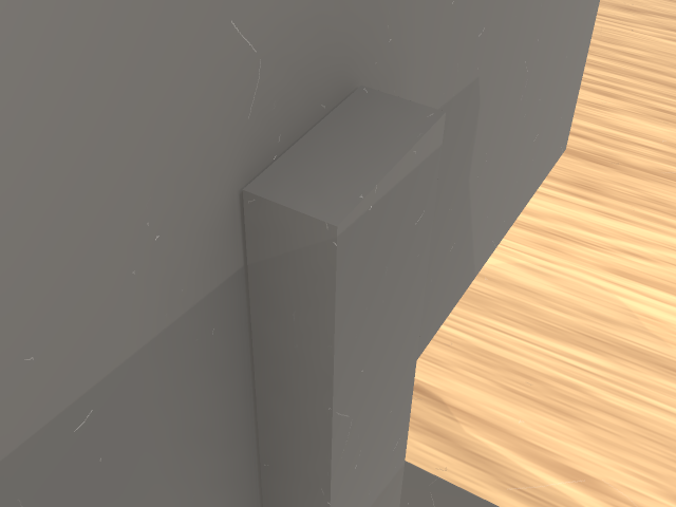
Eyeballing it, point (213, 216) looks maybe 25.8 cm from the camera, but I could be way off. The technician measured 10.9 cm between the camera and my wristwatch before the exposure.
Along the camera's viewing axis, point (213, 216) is 19.5 cm out.
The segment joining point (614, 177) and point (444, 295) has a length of 34.3 cm.
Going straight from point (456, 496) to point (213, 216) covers 30.3 cm.
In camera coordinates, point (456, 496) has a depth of 45.2 cm.
